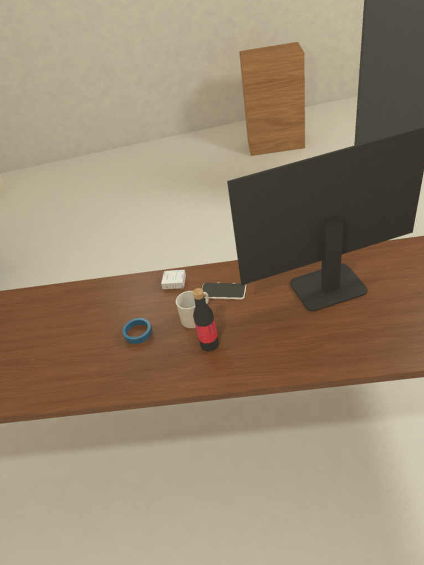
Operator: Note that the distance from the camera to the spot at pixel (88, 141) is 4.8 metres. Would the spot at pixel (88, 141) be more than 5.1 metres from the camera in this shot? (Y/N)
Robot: N
